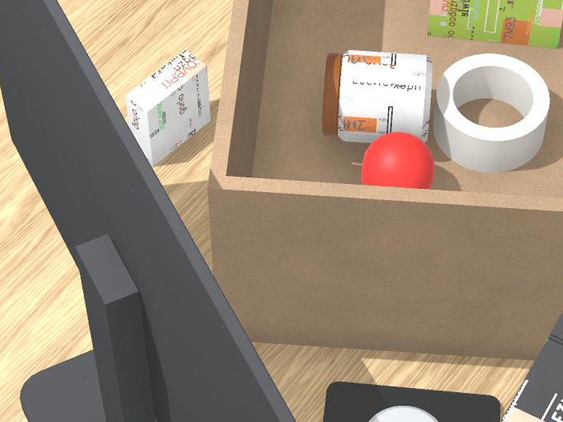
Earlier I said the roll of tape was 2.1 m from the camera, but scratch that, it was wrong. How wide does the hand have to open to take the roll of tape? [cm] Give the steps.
Distance ≈ 162.0 cm
Opposite edges: (435, 106), (546, 120)
Size in pixels = √((546 - 435)² + (120 - 106)²) = 112 px
Focal length ≈ 1740 px
True size = distance × size in pixels / focal length = 162.0 × 112 / 1740 = 10.4 cm
